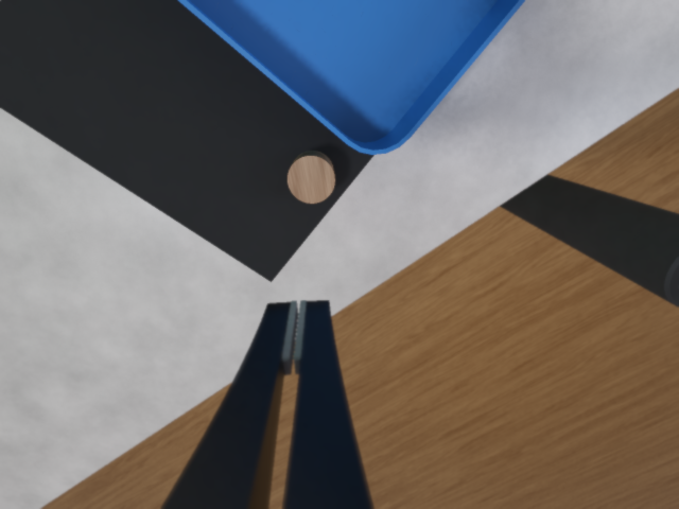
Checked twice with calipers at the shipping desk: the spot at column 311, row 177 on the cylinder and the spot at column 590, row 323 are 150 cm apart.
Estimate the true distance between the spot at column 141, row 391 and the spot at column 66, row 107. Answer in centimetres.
28.2 cm
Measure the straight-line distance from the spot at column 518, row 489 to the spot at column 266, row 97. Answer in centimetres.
219.4 cm
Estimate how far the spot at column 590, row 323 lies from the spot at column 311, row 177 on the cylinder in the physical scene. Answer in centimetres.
150 cm
